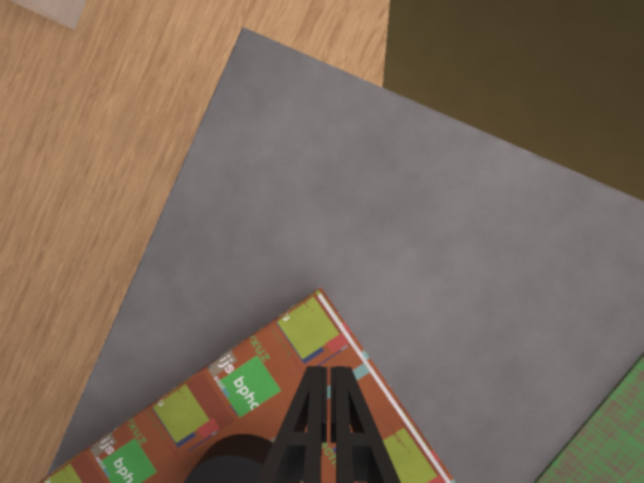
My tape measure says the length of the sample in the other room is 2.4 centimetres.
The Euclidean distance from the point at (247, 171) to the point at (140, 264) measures 7.8 centimetres.
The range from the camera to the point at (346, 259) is 19.2 centimetres.
